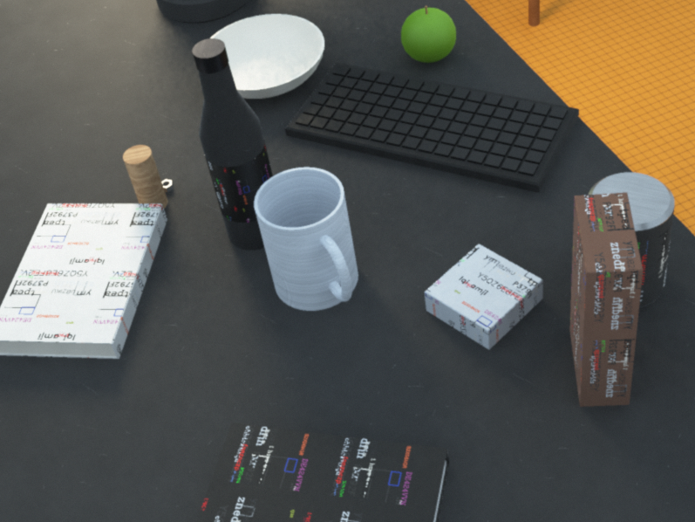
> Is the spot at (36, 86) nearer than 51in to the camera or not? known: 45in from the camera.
Yes
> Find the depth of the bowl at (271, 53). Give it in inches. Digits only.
44.3
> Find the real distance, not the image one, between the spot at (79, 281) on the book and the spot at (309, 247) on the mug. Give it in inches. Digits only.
8.4
